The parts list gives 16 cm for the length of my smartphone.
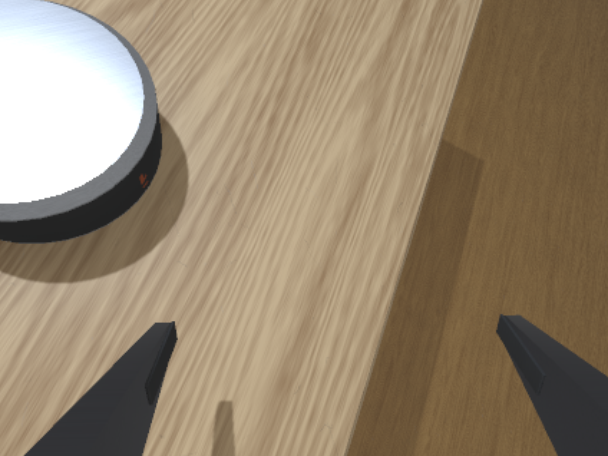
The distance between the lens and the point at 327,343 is 17 cm.
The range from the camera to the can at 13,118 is 13 cm.
